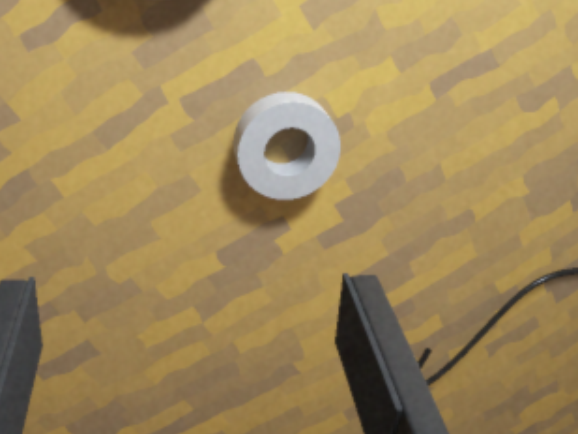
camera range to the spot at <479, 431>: 639 mm
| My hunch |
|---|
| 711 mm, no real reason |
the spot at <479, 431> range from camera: 639 mm
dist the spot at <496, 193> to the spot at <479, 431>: 241 mm
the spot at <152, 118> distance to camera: 440 mm
